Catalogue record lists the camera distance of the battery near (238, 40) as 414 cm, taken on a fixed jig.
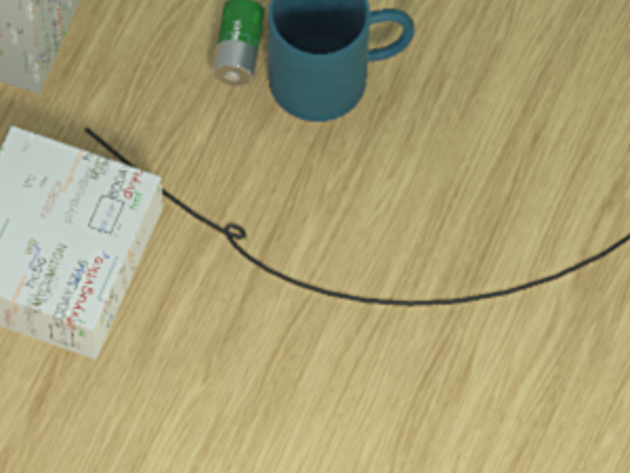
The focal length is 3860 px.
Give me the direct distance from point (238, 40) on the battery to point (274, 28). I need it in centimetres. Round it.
11 cm.
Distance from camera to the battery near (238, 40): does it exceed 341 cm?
Yes.
